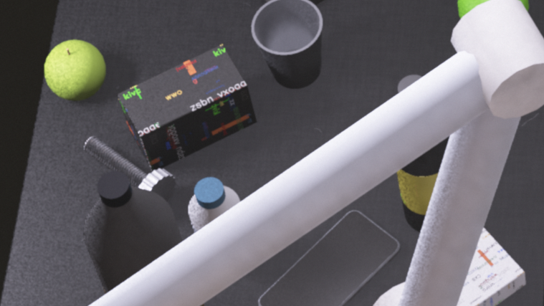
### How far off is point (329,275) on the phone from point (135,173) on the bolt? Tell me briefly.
Approximately 24cm.

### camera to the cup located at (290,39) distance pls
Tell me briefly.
261cm.

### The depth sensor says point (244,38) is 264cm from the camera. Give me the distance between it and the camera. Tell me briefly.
Depth: 264cm.

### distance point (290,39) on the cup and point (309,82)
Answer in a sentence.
It comes to 5cm.

